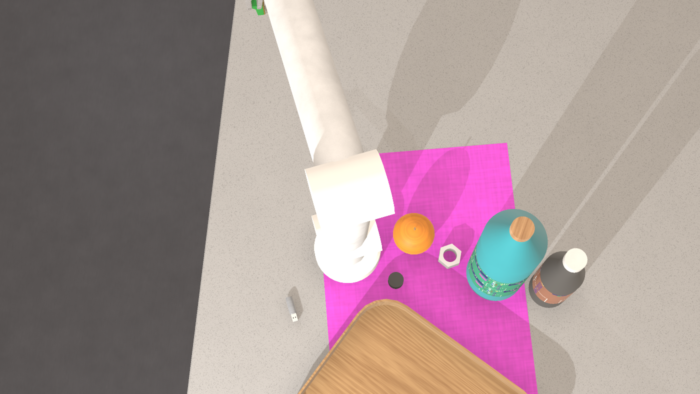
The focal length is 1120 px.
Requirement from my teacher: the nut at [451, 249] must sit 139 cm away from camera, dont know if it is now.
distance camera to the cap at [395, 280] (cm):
170
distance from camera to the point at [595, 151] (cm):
176
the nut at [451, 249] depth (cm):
171
